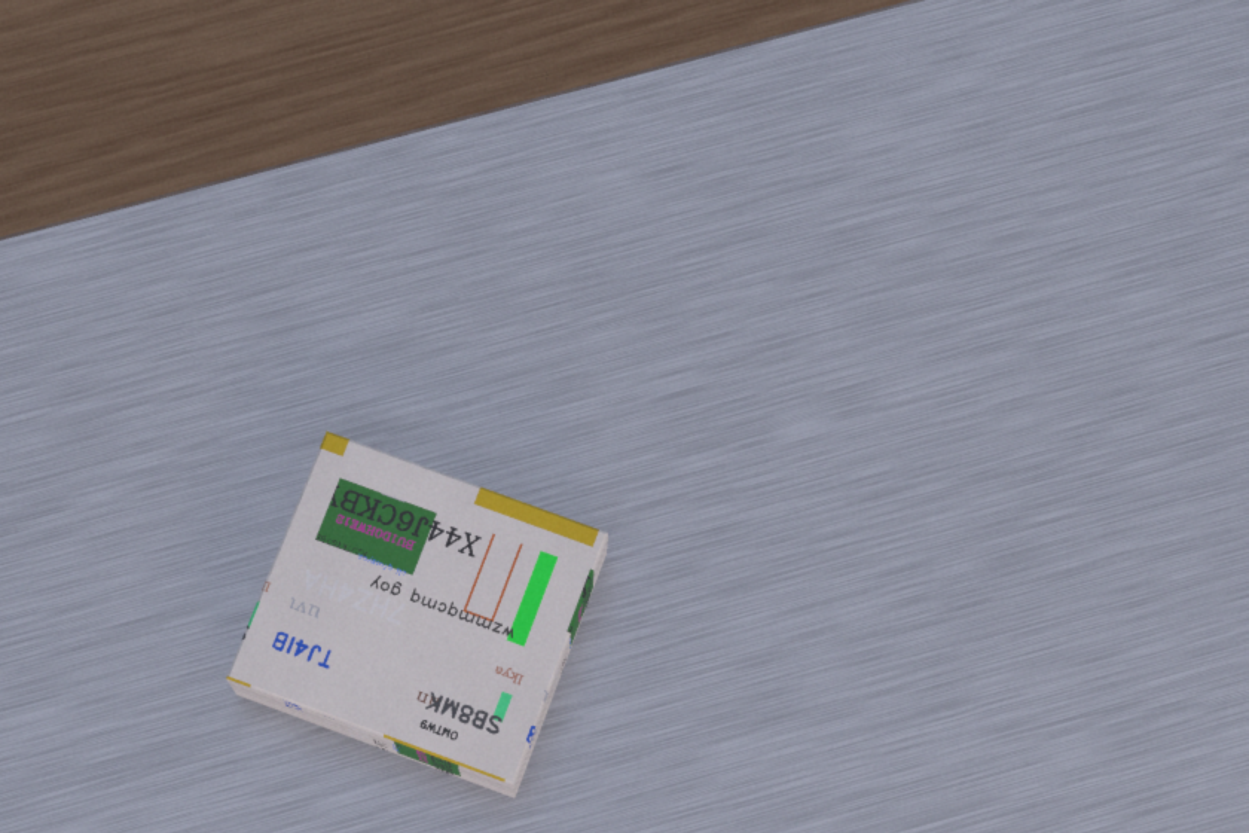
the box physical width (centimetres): 9
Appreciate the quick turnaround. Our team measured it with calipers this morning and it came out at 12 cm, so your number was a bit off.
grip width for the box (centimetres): 12
